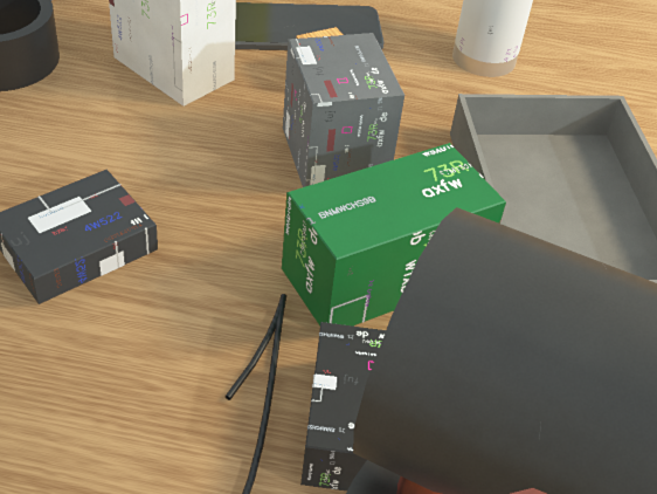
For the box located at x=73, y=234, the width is 9.3 cm.
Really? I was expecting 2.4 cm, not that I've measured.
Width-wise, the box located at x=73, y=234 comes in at 9.3 cm.
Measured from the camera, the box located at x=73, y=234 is 61.7 cm away.
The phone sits 86 cm from the camera.
